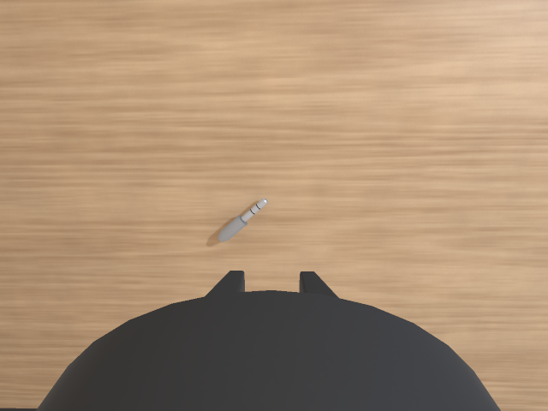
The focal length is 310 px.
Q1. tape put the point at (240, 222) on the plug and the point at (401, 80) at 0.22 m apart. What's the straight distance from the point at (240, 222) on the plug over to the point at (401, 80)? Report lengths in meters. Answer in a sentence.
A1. A straight line from the point at (240, 222) on the plug to the point at (401, 80) would be 0.22 m long.

